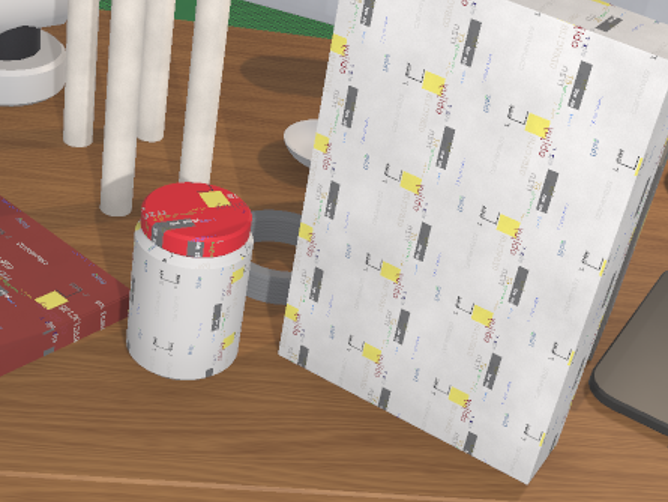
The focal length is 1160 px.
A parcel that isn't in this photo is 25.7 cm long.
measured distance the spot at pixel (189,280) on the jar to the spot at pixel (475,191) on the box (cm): 18.5
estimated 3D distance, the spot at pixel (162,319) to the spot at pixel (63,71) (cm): 41.7
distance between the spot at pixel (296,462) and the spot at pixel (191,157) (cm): 30.2
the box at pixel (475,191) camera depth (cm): 67.4
